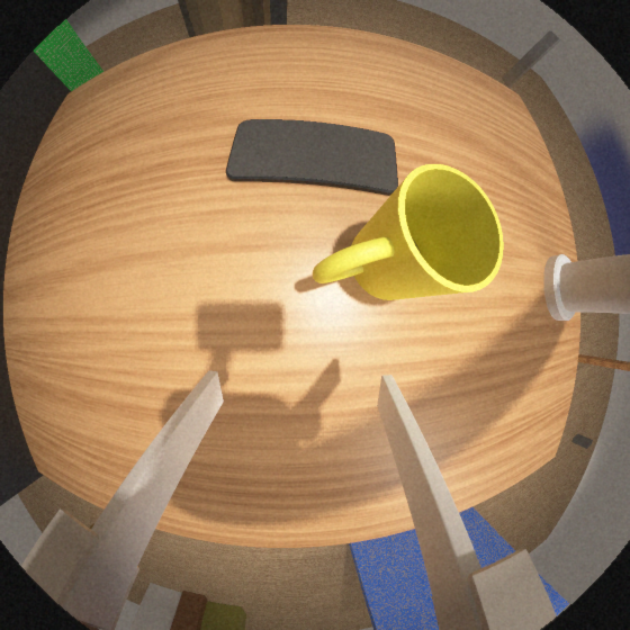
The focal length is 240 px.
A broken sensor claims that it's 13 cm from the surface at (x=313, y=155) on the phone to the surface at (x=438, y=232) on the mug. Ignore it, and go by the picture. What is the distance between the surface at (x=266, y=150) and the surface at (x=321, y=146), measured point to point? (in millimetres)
47 millimetres
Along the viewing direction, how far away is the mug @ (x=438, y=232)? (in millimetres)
151 millimetres
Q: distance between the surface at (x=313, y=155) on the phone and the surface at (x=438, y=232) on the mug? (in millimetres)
119 millimetres
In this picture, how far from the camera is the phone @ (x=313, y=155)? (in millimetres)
172 millimetres
